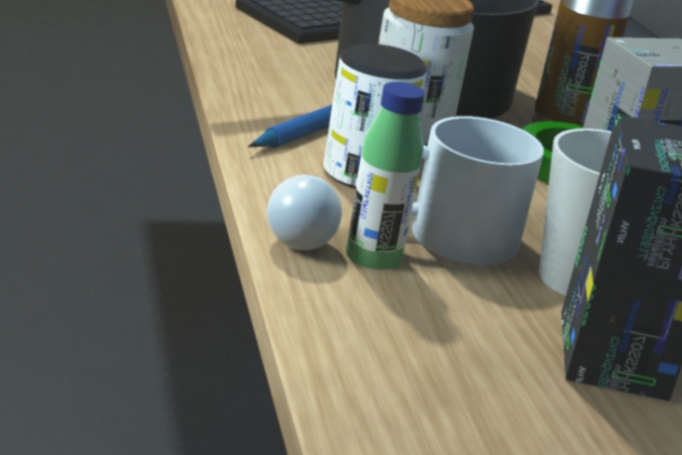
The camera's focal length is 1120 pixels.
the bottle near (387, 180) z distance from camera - 806 millimeters
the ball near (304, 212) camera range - 816 millimeters
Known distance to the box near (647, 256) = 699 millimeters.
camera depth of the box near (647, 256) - 699 millimeters
